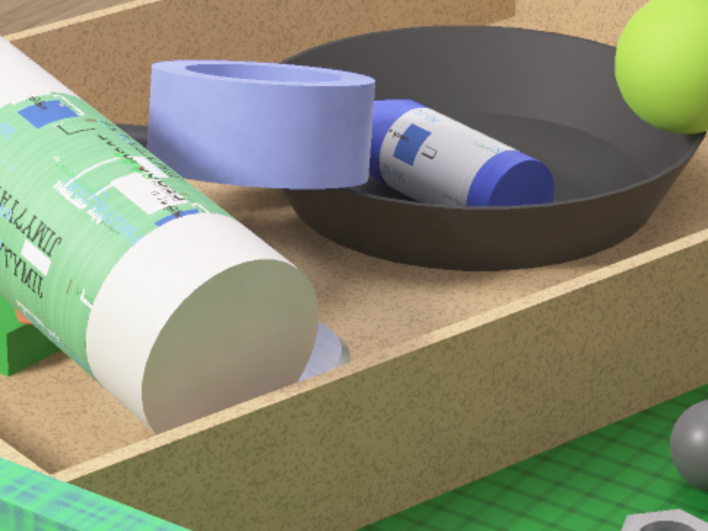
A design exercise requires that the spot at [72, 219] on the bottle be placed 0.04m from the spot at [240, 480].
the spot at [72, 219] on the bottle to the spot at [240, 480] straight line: 0.128m
